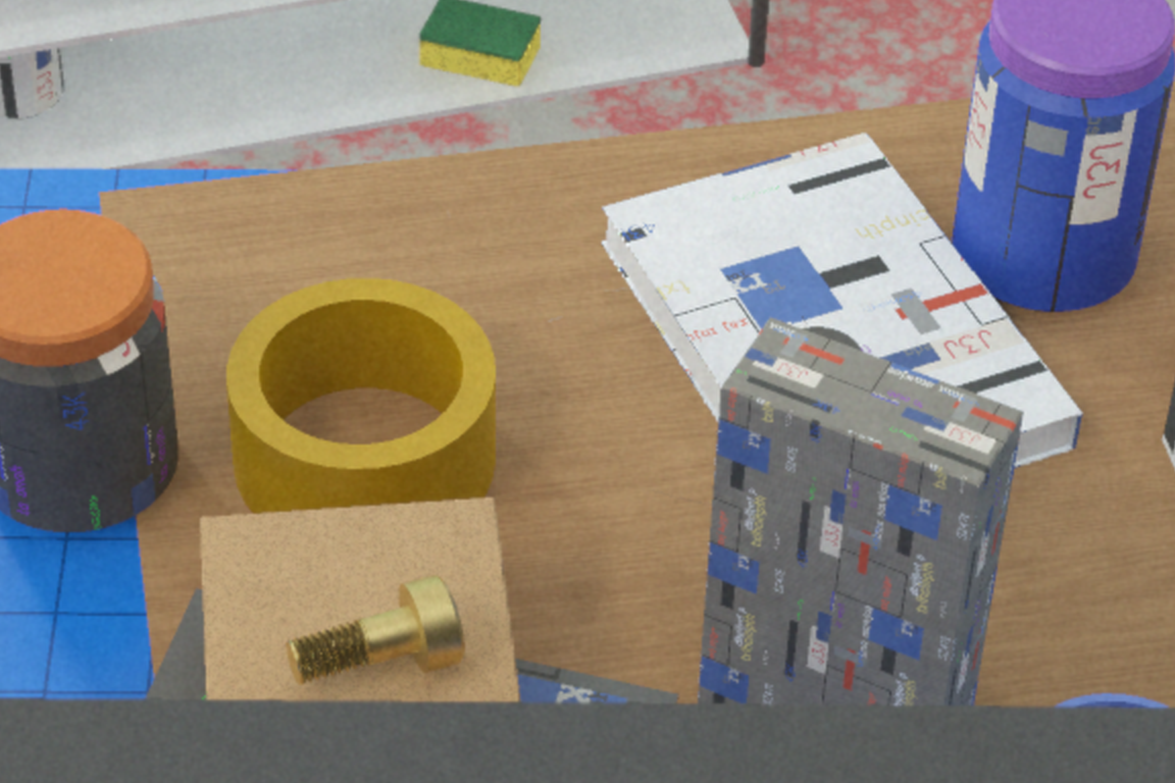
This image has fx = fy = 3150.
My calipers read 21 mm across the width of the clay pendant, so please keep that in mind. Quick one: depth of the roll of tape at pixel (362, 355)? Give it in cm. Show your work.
Physical size ≈ 9.8 cm
Opposite edges: (229, 401), (494, 383)
Apparent size = √((494 − 229)² + (401 − 383)²) = 266 px
Depth = focal length × physical size / apparent size = 3150 × 9.8 / 266 = 116.1 cm
